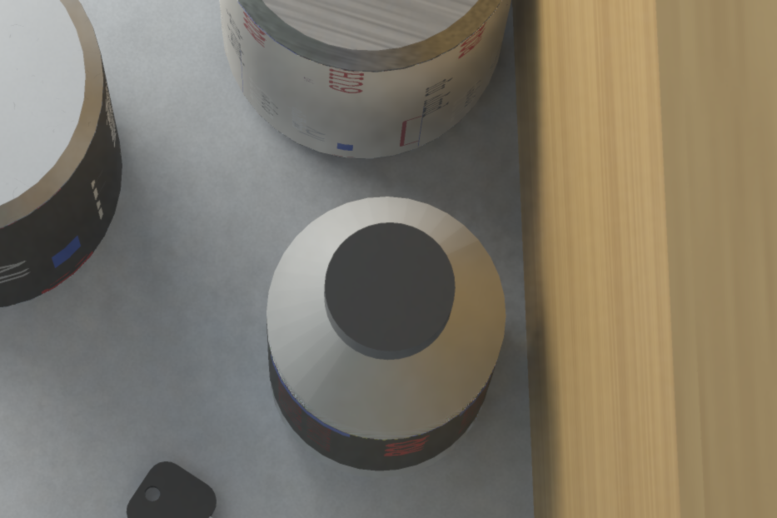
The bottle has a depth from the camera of 0.905 m.
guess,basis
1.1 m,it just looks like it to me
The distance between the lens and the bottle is 0.905 m.
